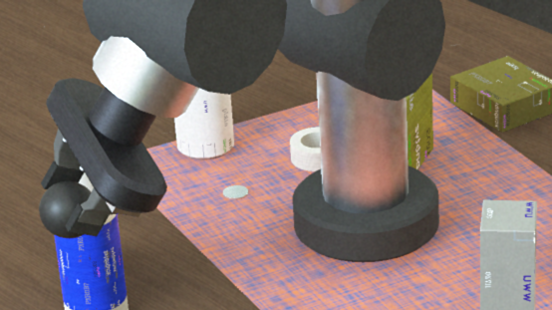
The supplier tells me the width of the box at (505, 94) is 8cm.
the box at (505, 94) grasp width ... 8cm
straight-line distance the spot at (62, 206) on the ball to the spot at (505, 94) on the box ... 52cm
